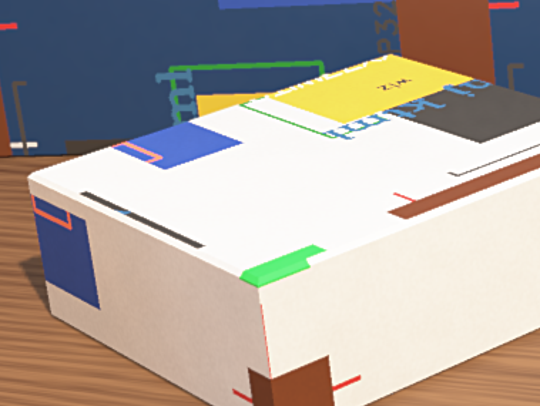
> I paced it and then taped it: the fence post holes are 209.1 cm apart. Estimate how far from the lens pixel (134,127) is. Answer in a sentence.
I'd say 43.8 cm.
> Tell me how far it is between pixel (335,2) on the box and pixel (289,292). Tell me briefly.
Estimated: 12.5 cm.
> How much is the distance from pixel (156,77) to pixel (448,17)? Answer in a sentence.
They're about 6.4 cm apart.
